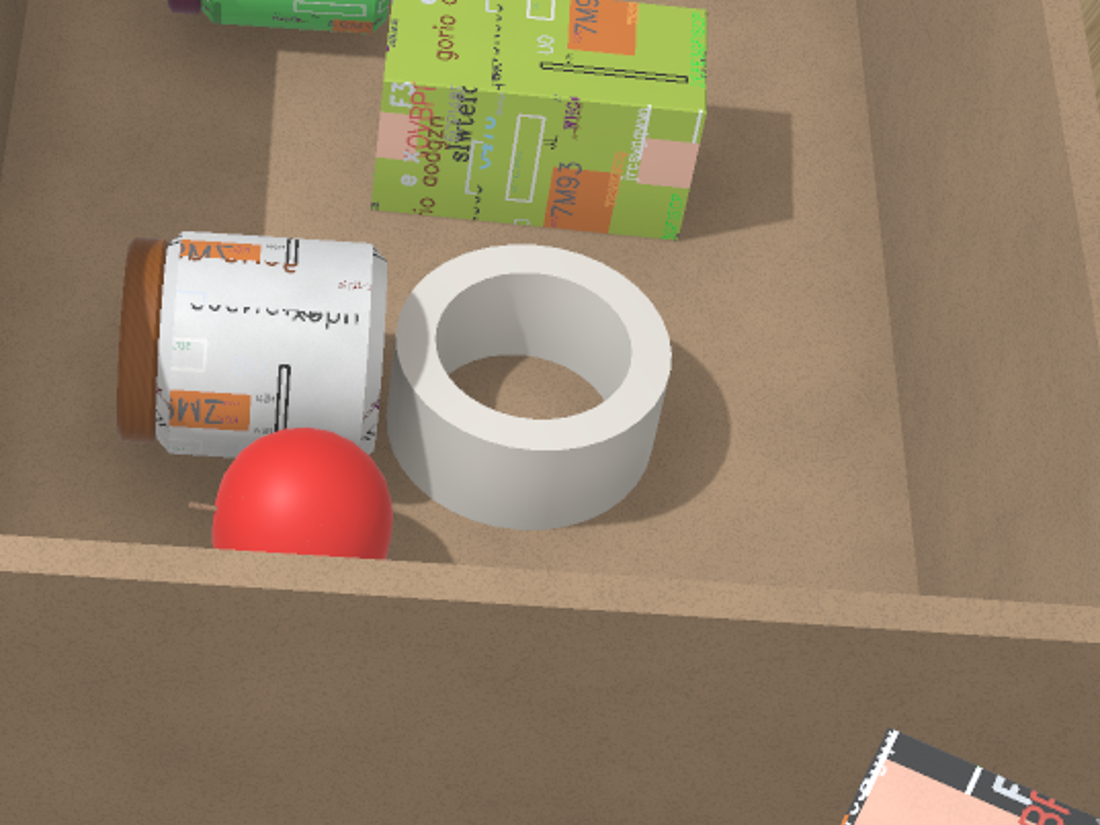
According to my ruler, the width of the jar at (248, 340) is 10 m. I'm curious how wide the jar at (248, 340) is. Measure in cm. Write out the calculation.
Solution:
10 m can't be right, so I'll go by the picture.
Depth: about 104.6 cm
Endpoints: (119, 338), (381, 355)
Size in pixels = sqrt((381 - 119)^2 + (355 - 338)^2) = 263 px
Focal length: about 2820 px
True size = depth * size in pixels / focal length = 104.6 * 263 / 2820 = 9.8 cm
